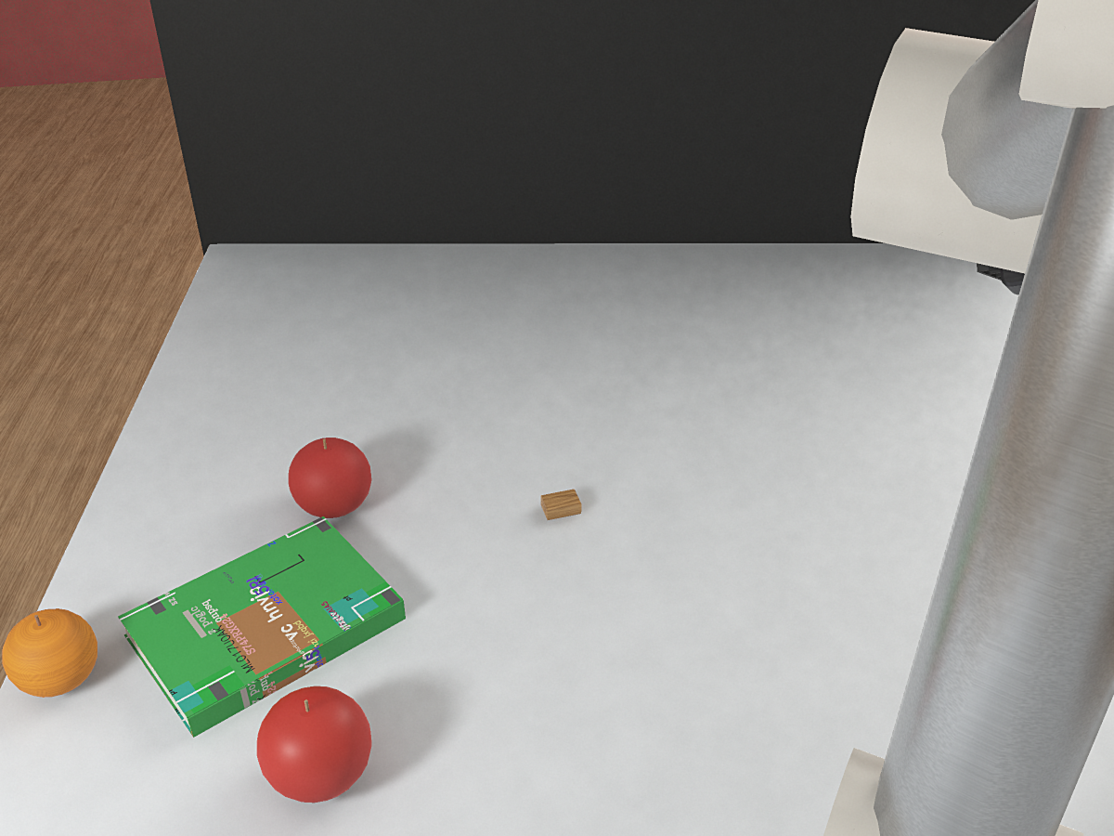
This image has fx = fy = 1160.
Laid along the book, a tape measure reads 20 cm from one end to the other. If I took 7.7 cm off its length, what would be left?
12.3 cm
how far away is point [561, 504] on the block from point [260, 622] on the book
29.9 cm
